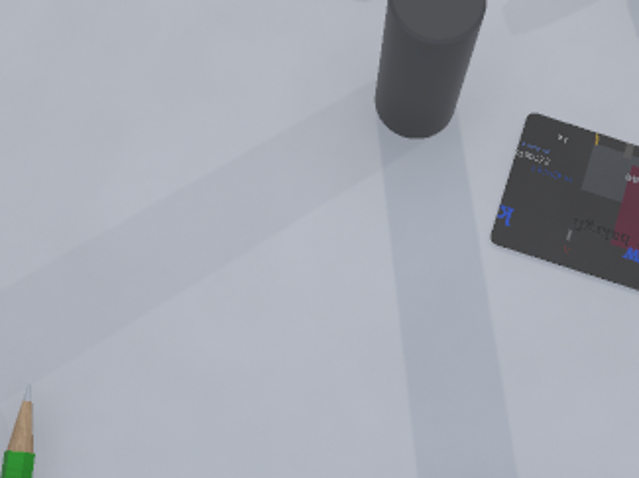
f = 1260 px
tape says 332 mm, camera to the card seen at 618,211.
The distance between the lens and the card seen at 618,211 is 332 mm.
